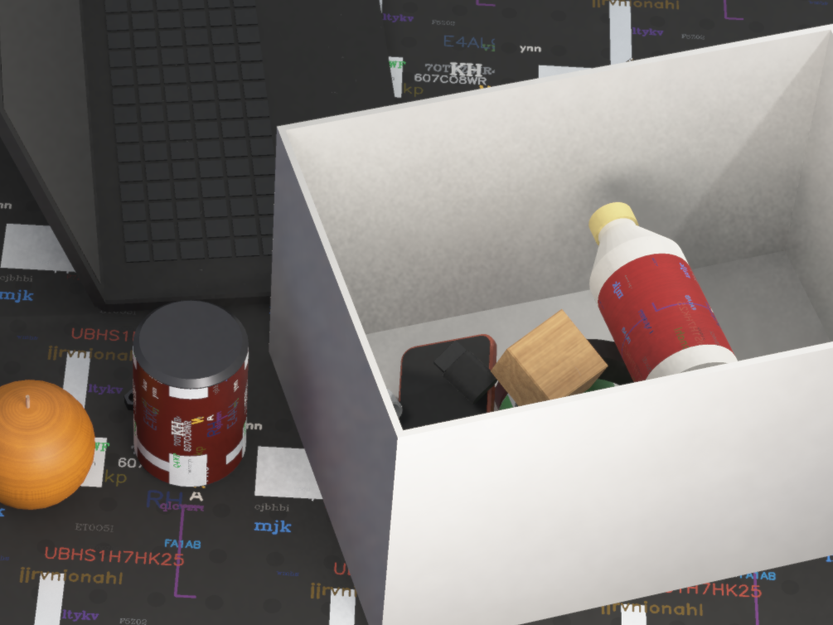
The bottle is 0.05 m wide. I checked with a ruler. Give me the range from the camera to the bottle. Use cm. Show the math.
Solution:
Actual size ≈ 5.0 cm (your figure)
Endpoints: (603, 315), (692, 272)
Size in pixels = √((692 − 603)² + (315 − 272)²) = 99 px
Focal length ≈ 3350 px
Depth = focal length × actual size / size in pixels = 3350 × 5.0 / 99 = 169.2 cm
